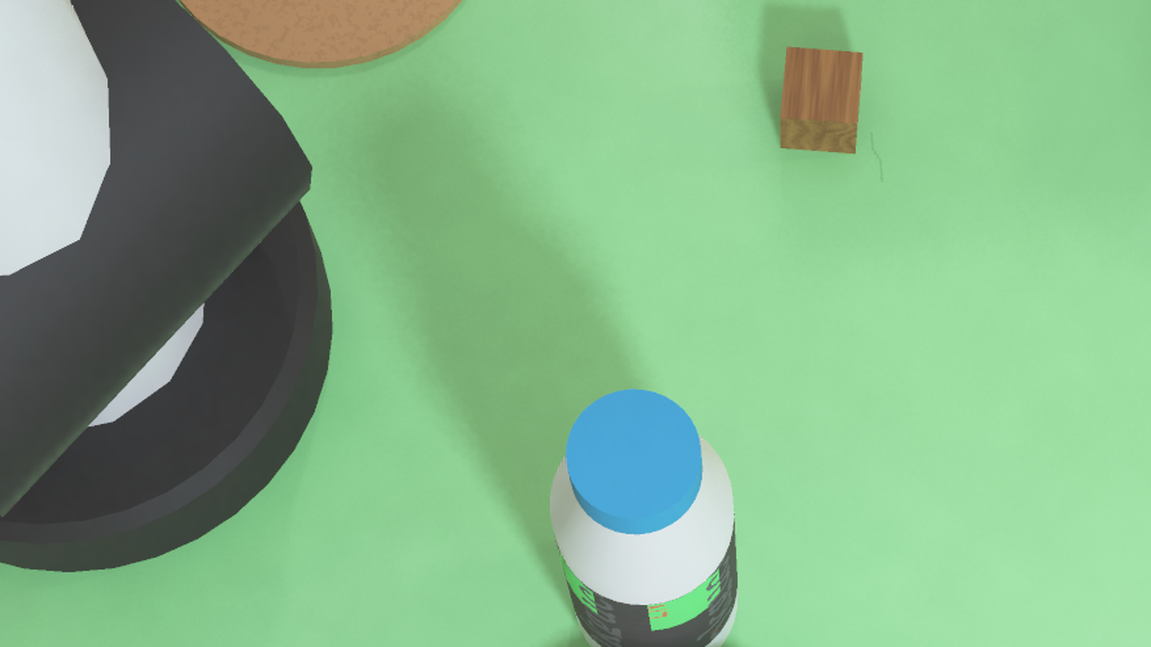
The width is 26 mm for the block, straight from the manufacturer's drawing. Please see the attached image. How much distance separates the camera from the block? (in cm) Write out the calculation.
Real size = 2.6 cm (your figure)
Opposite edges: (783, 97), (859, 103)
Size in the image = √((859 - 783)² + (103 - 97)²) = 76 px
Focal length ≈ 2980 px
Distance from the camera = focal length · real size / size in the image = 2980 · 2.6 / 76 = 101.9 cm
